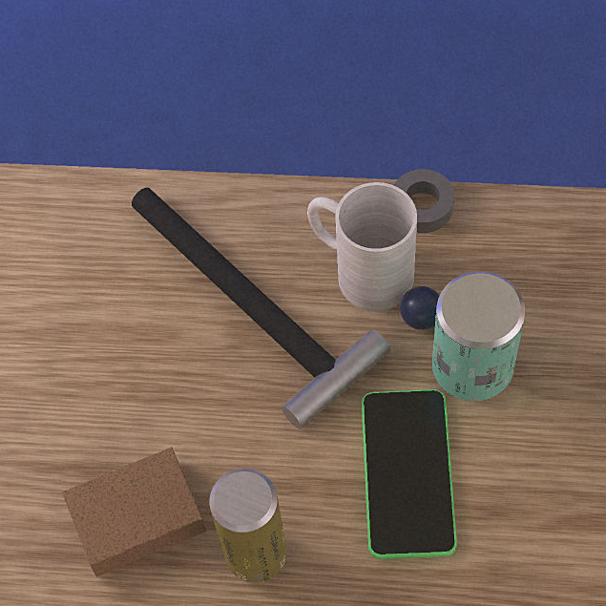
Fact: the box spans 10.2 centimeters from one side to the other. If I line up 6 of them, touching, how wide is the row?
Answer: 61.2 centimeters
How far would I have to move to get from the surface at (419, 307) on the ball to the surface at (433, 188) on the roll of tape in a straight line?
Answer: ~14.7 centimeters
